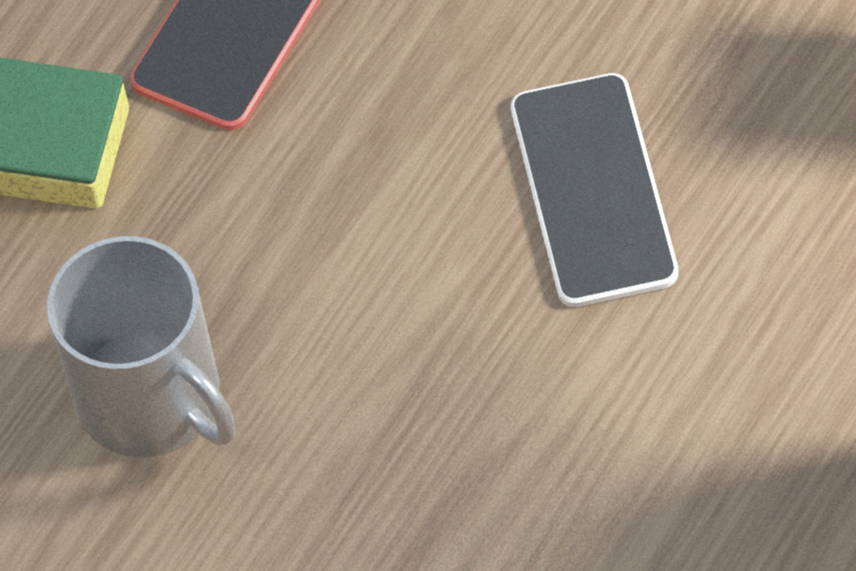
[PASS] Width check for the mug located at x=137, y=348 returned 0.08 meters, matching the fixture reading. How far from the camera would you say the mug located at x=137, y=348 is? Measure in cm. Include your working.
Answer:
Actual span = 8.0 cm (your figure)
Endpoints: (64, 369), (207, 330)
Span in the image = sqrt((207 - 64)^2 + (369 - 330)^2) = 148 px
Focal length: about 4400 px
Distance from the camera = focal length * actual span / span in the image = 4400 * 8.0 / 148 = 237.8 cm
